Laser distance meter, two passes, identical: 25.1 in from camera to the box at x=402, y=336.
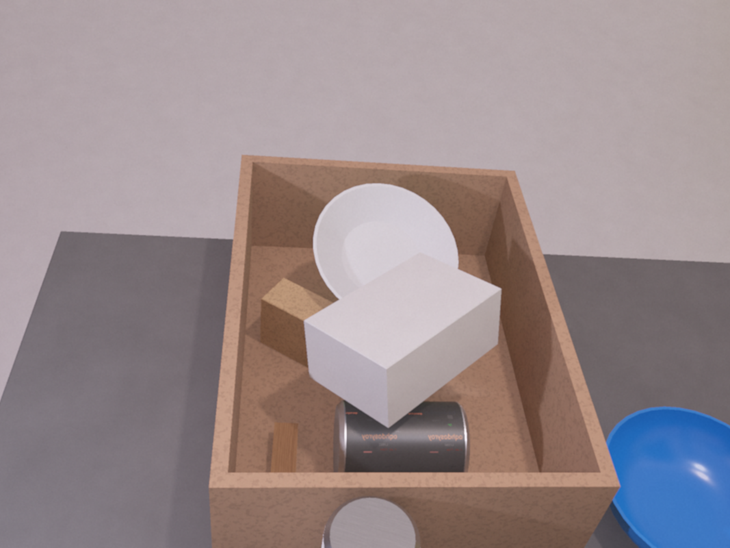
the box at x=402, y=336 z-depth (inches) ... 25.1
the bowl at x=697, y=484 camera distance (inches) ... 29.4
